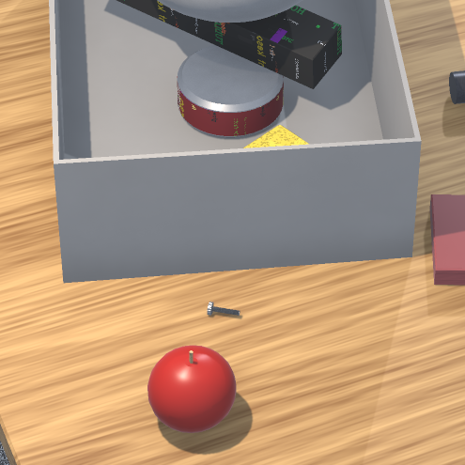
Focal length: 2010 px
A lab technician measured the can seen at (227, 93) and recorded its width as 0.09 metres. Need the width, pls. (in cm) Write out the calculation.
Physical size ≈ 9.0 cm (given)
No estimate is needed, so the answer is 9.0 cm.
